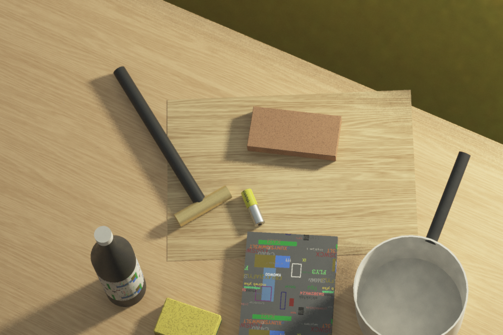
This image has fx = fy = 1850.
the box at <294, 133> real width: 0.09 m
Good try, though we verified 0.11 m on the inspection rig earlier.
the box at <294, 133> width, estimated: 0.11 m
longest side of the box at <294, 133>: 0.21 m
